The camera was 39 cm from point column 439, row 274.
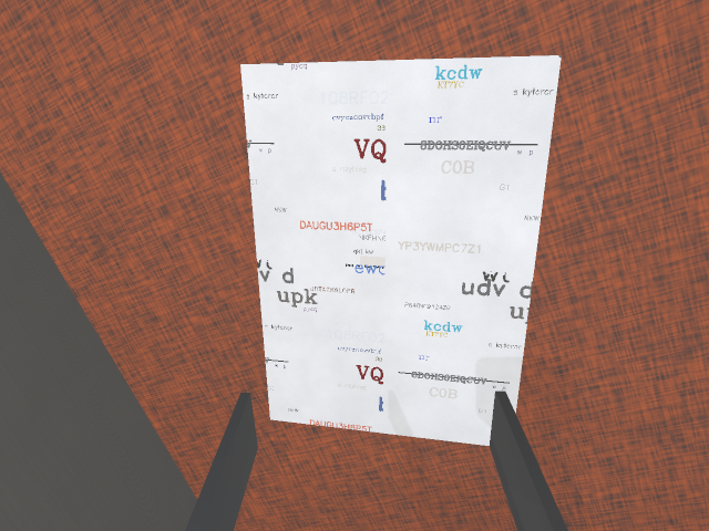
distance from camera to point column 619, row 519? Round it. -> 44 cm.
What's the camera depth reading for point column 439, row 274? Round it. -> No need to estimate: it's 39 cm.
